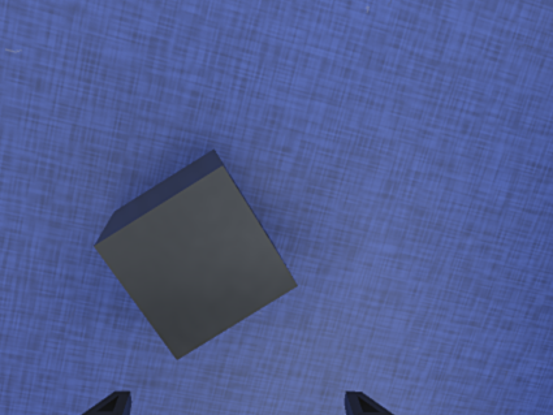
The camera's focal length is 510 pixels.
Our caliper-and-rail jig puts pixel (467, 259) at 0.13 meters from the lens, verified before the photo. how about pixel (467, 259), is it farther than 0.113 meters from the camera yes
